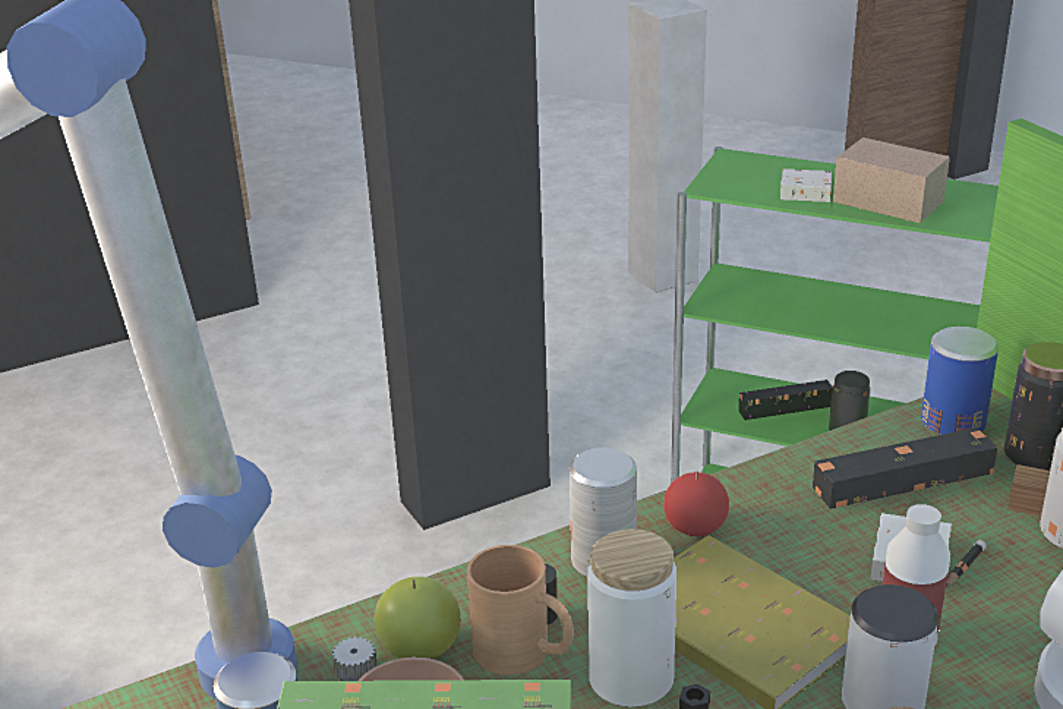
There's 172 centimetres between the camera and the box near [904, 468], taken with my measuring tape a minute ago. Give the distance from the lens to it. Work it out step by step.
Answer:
Depth ≈ 172.0 cm (your figure)
So the depth is 172.0 cm.
